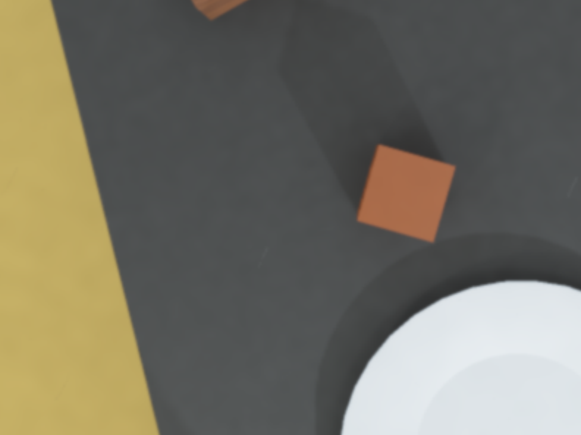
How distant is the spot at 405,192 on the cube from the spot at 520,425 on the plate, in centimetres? 15.9
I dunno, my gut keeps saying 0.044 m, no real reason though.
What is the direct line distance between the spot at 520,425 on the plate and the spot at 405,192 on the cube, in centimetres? 15.9
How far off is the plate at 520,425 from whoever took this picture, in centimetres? 42.5
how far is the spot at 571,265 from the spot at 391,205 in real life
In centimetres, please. 12
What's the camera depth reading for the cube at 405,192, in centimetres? 38.1
